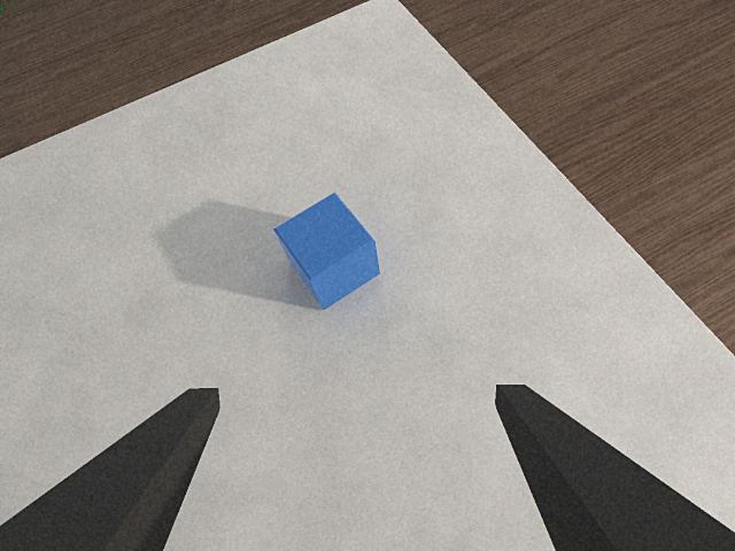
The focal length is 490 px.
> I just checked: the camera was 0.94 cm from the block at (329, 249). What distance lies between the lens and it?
0.94 cm can't be right. It looks like about 33.9 cm.
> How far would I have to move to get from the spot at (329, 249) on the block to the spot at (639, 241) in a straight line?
98.4 cm
